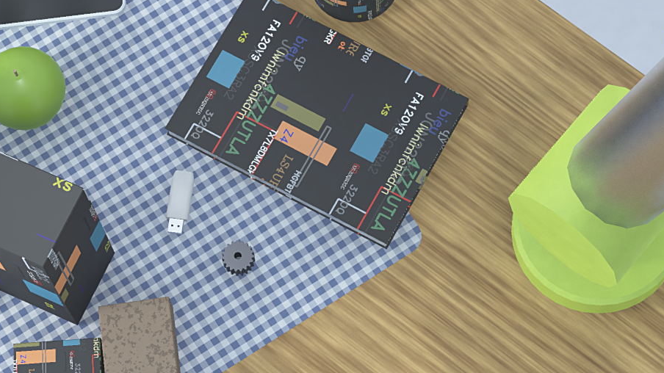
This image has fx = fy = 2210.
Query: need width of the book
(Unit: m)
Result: 0.15 m.
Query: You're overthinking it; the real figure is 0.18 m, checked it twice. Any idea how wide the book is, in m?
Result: 0.18 m.
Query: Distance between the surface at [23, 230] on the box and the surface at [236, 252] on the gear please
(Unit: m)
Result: 0.27 m.
